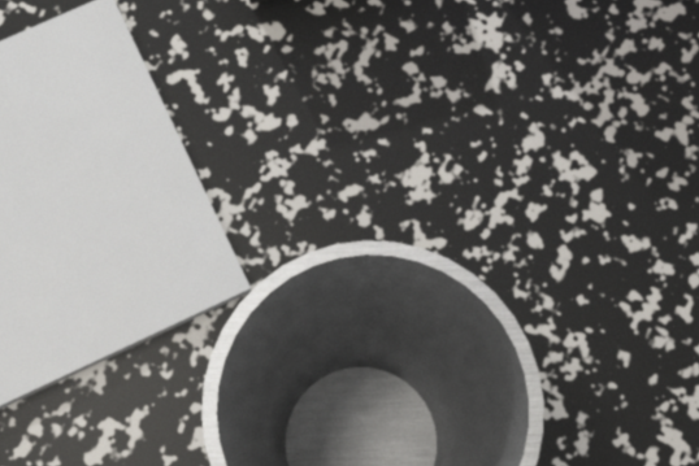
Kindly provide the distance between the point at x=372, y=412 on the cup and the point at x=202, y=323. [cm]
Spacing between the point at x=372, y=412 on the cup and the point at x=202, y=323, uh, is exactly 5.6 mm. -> It looks closer to 5.6 cm, so I'd double-check that 5.6 mm.
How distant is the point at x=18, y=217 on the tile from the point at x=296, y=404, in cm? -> Estimated: 9.9 cm.
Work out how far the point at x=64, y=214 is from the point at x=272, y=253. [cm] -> I get 6.2 cm.
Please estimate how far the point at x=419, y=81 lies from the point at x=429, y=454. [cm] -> They're about 11.4 cm apart.
